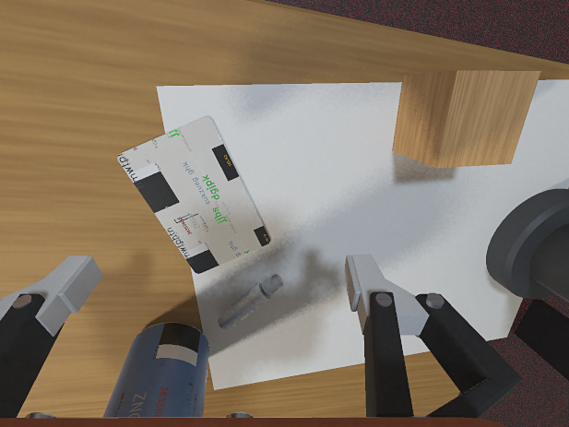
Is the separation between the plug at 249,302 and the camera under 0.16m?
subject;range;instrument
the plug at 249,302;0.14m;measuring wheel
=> Yes.
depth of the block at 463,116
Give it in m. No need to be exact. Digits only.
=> 0.09
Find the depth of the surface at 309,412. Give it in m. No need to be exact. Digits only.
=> 0.2
